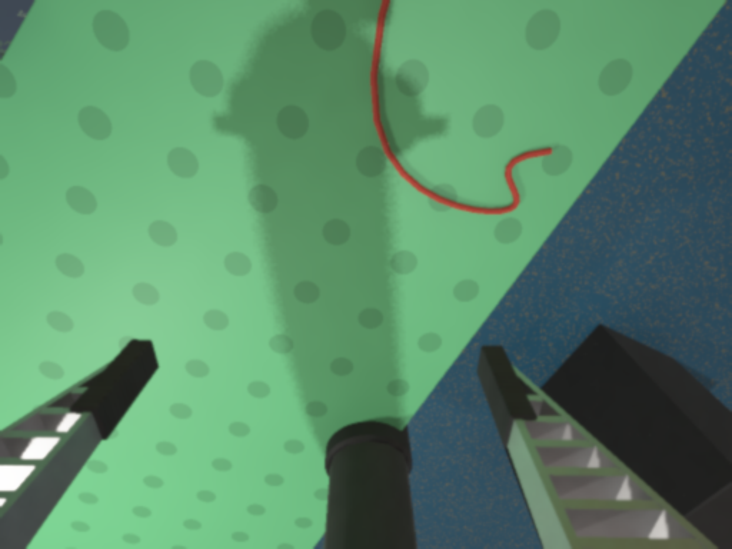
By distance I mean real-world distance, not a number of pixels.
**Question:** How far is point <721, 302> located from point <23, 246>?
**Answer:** About 165.6 centimeters apart.

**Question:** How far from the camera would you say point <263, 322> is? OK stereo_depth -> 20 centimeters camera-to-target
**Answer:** The camera is 20 centimeters from point <263, 322>.

